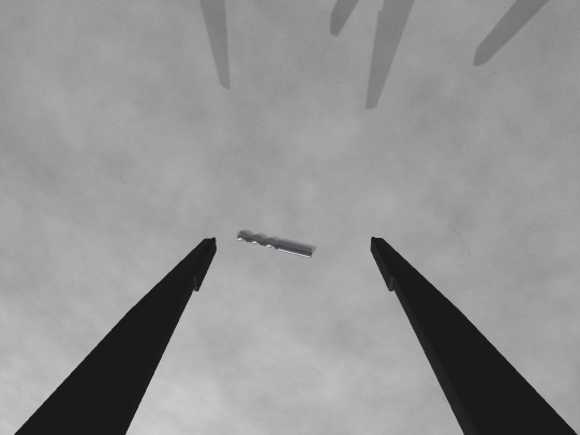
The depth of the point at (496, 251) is 22 centimetres.
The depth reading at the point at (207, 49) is 20 centimetres.
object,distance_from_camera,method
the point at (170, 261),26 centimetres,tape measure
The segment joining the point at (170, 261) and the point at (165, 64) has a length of 14 centimetres.
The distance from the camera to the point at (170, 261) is 26 centimetres.
